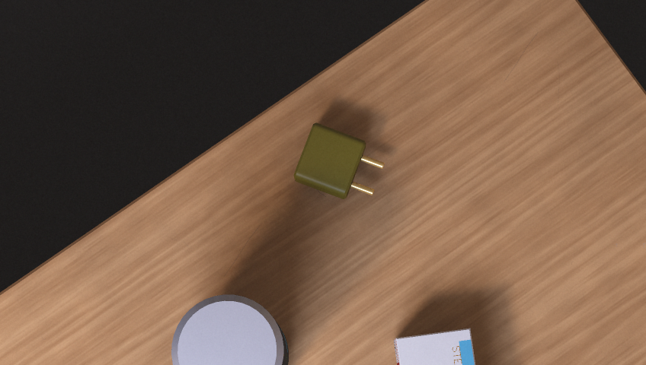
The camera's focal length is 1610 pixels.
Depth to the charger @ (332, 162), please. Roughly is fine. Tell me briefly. Approximately 41 inches.
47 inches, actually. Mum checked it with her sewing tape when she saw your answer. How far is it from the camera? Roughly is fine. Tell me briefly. No need to estimate: it's 47 inches.
